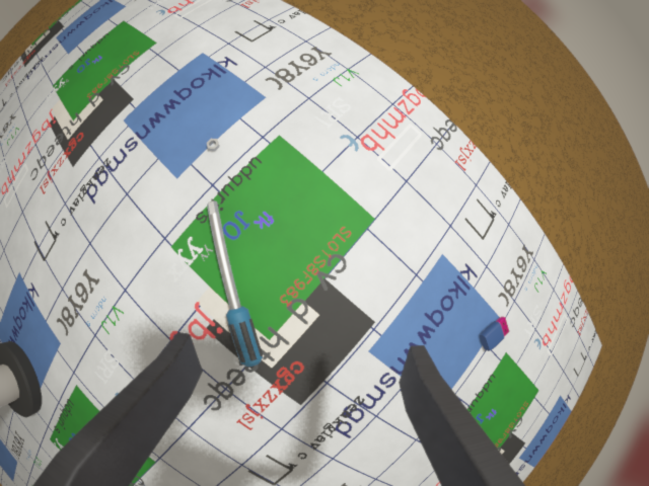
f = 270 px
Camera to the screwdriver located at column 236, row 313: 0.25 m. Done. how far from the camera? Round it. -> 0.25 m
